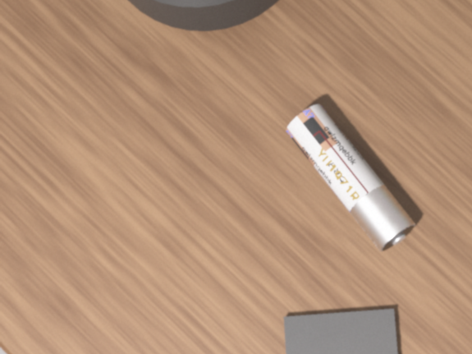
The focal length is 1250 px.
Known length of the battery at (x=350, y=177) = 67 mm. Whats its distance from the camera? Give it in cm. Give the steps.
Actual size = 6.7 cm (given)
Edges: (299, 114), (400, 241)
Size in pixels = √((400 − 299)² + (241 − 114)²) = 162 px
Depth = focal length × actual size / size in pixels = 1250 × 6.7 / 162 = 51.7 cm
